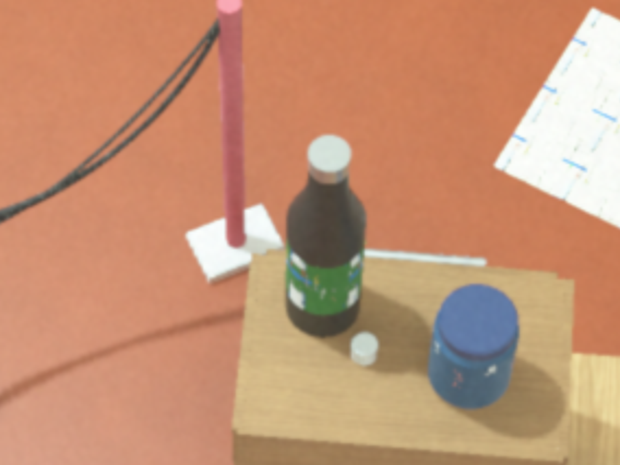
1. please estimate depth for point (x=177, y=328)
It's roughly 2.04 meters from the lens.
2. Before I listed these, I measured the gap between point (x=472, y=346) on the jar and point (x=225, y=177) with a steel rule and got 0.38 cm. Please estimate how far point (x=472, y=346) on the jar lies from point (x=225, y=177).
That 0.38 cm doesn't fit this picture. I'd estimate 0.38 meters.
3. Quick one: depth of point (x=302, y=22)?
Somewhere near 2.21 meters.
